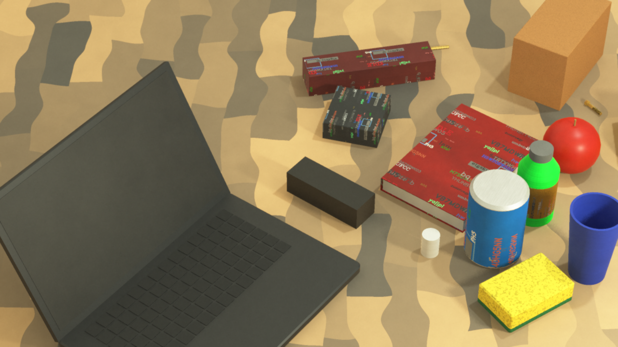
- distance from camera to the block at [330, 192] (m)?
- 2.02 m.
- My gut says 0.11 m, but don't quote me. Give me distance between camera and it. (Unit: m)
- 2.02 m.
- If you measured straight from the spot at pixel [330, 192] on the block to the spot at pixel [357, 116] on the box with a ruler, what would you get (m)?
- 0.16 m.
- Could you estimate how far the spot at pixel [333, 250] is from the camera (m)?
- 1.97 m.
